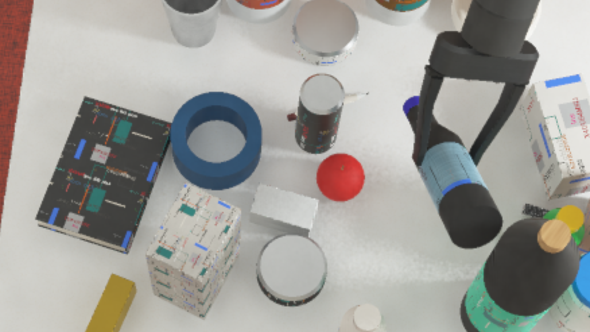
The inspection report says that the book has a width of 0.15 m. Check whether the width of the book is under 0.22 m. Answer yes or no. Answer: yes
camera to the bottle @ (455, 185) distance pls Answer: 1.78 m.
